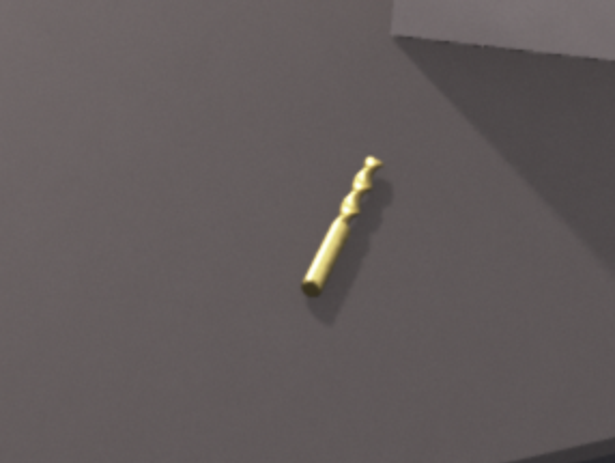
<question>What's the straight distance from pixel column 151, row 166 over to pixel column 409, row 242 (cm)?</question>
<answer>Approximately 5.7 cm.</answer>
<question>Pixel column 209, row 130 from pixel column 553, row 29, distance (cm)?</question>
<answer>Approximately 8.8 cm.</answer>
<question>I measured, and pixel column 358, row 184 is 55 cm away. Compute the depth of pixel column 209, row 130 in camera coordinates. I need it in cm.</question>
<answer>Approximately 57.1 cm.</answer>
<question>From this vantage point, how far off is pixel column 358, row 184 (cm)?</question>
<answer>55 cm.</answer>
